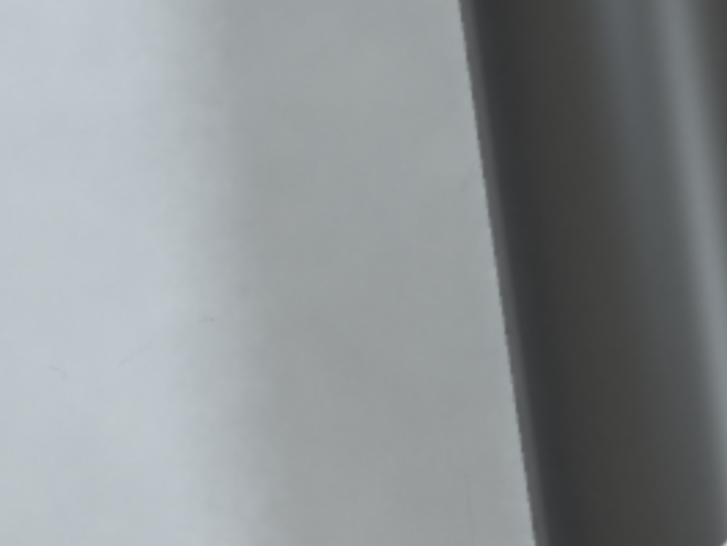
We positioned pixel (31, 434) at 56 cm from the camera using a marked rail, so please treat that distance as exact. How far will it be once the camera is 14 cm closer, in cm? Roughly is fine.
That comes to 42 cm.
